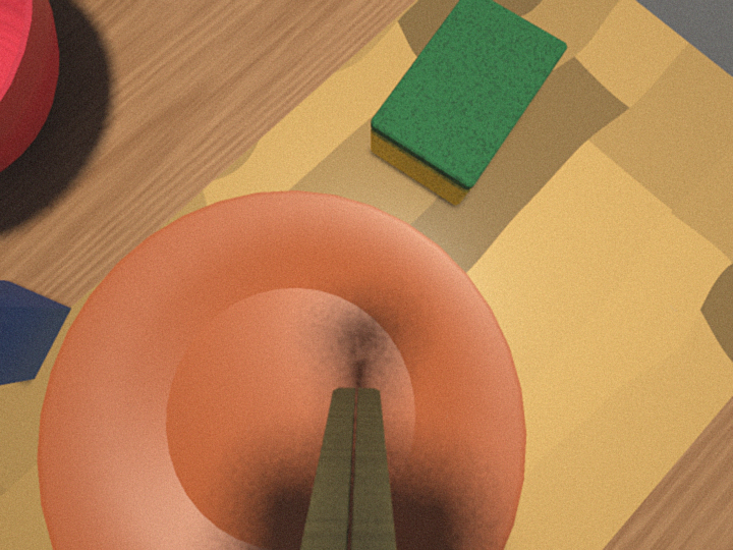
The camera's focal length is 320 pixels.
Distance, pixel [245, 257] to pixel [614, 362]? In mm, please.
approx 201 millimeters
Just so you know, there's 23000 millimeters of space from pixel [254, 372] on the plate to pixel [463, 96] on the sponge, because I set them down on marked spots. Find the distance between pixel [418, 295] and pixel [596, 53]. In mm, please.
Roughly 184 millimeters.
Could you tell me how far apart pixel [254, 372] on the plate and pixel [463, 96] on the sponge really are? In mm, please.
About 175 millimeters, going by the photo. Is 23000 millimeters a typo?
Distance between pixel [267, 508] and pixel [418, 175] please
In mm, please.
They're about 186 millimeters apart.
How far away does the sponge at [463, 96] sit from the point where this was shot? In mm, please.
About 157 millimeters from the camera.
